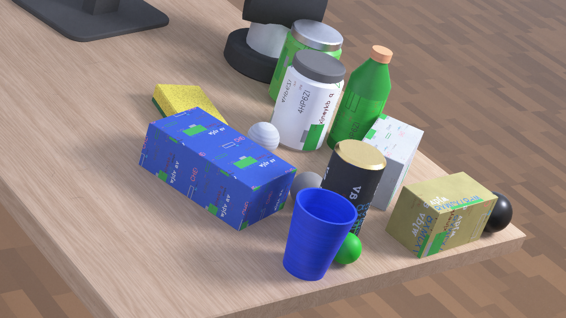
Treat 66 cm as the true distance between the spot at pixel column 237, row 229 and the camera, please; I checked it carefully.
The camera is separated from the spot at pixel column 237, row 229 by 66 cm.
